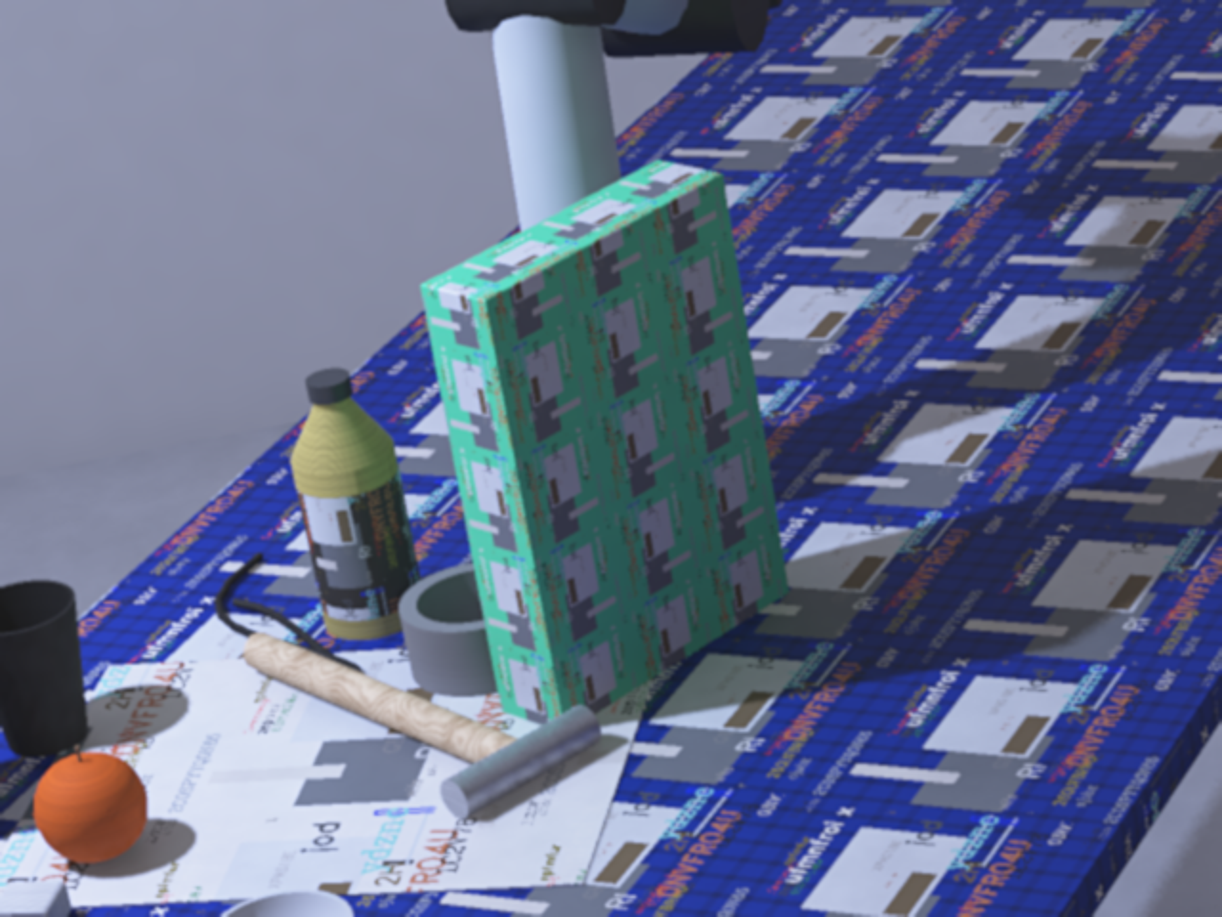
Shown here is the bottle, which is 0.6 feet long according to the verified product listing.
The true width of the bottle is 0.2 feet.
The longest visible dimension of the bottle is 0.6 feet.
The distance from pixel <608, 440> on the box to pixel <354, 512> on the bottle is 0.7 feet.
